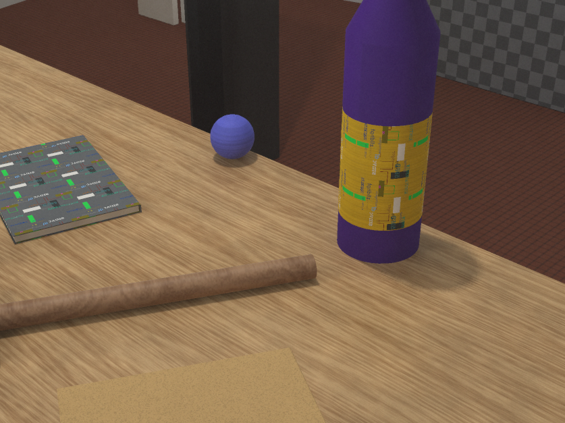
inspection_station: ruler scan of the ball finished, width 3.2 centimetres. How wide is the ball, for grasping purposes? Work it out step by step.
Actual size = 3.2 cm (your figure)
So the width is 3.2 cm.
